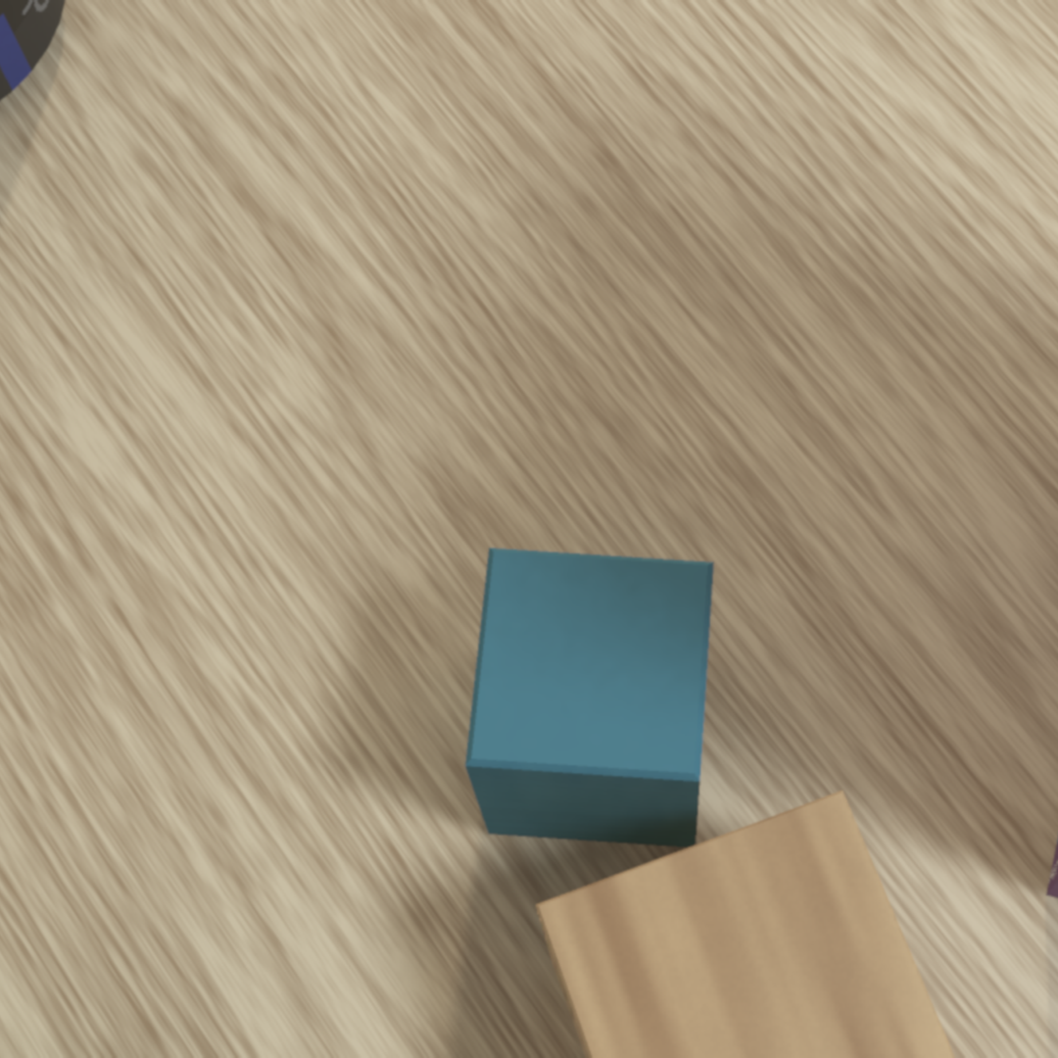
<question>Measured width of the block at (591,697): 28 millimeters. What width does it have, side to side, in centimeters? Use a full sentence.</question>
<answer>In reality, the block at (591,697) is 2.8 cm wide.</answer>
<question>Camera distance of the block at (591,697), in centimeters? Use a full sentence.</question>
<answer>The range from the camera to the block at (591,697) is 24.3 cm.</answer>
